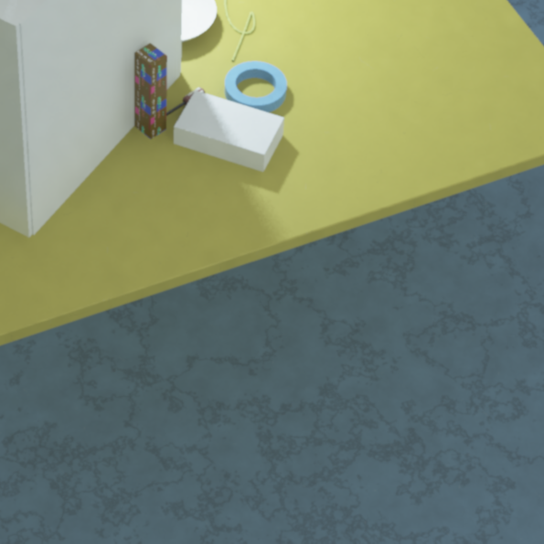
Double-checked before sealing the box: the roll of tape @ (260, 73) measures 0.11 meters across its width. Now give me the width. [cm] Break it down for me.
Real span ≈ 11.0 cm (as stated)
There's nothing to calculate: the width is 11.0 cm.
